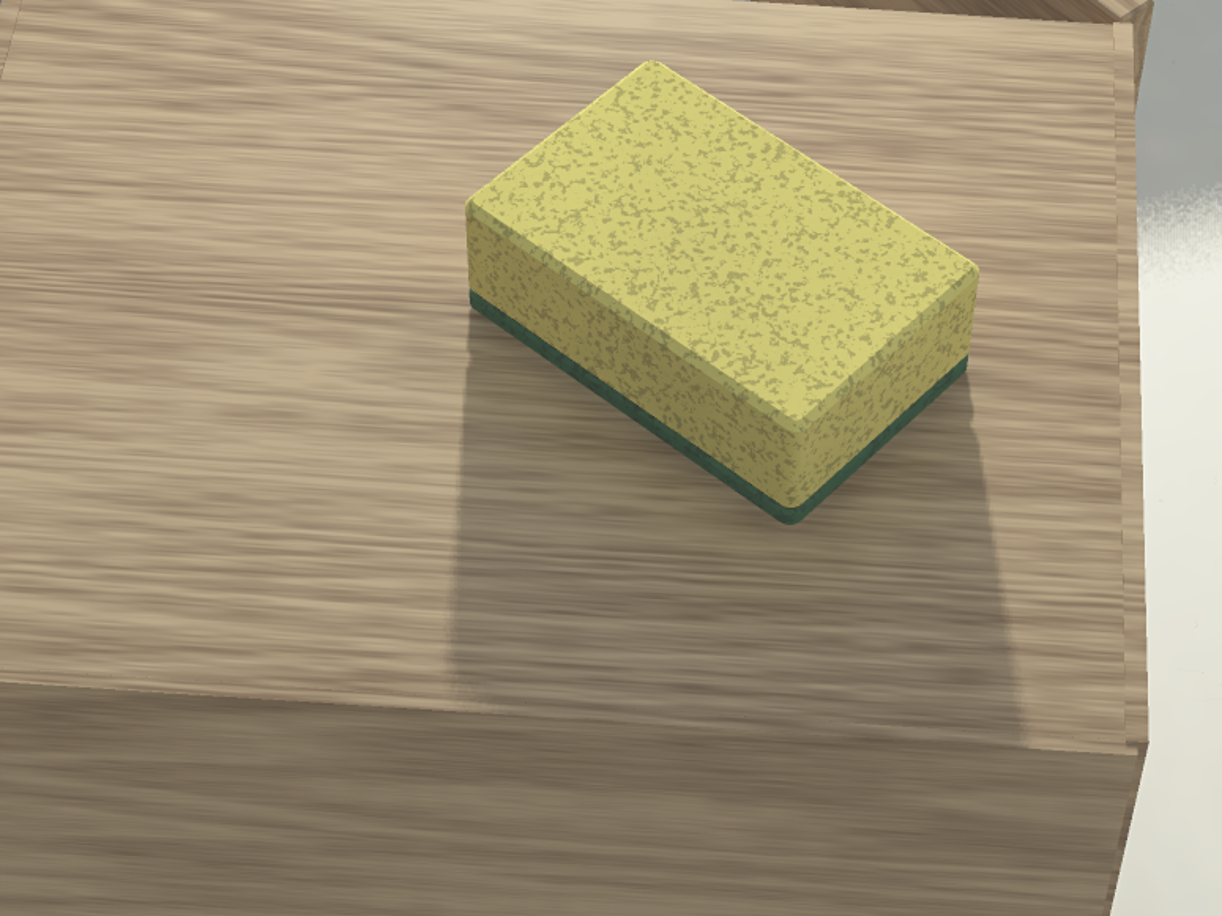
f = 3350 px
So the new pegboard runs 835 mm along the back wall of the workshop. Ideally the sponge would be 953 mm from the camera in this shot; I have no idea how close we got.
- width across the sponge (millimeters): 81
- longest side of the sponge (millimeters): 119
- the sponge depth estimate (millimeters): 825
